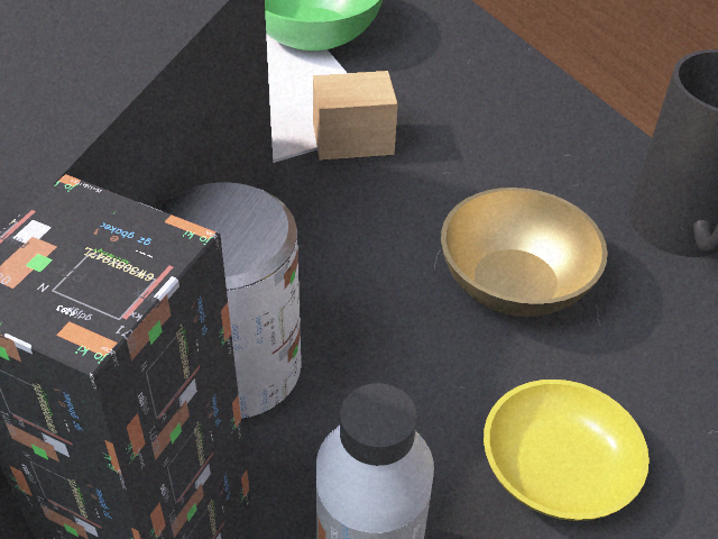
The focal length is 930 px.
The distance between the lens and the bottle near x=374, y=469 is 36.4 cm.
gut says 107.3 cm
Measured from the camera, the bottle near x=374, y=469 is 36.4 cm away.
